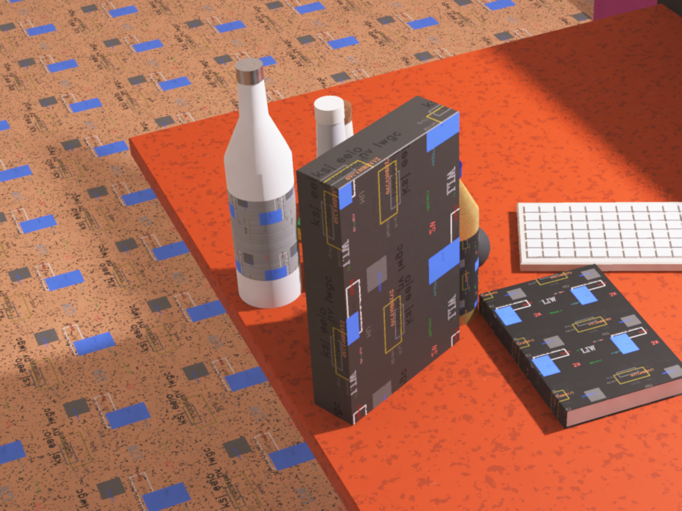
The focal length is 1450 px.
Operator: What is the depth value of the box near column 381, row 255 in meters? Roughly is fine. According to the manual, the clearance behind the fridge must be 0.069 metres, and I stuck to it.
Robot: 1.5
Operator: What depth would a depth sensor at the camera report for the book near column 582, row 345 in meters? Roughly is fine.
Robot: 1.6
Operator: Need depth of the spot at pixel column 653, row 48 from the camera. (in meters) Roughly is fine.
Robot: 2.2
